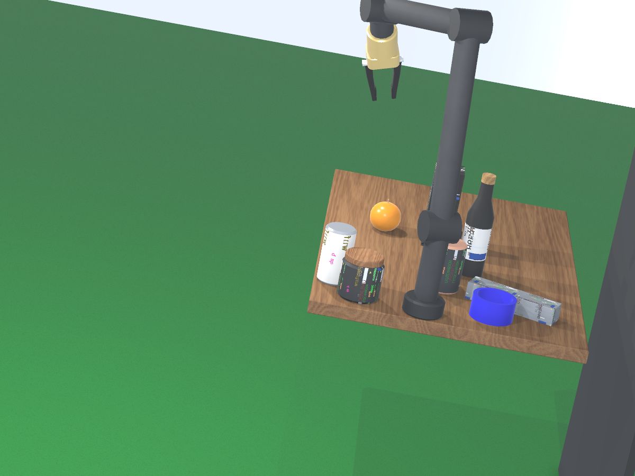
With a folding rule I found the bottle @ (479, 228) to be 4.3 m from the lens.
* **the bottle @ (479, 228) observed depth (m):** 4.3
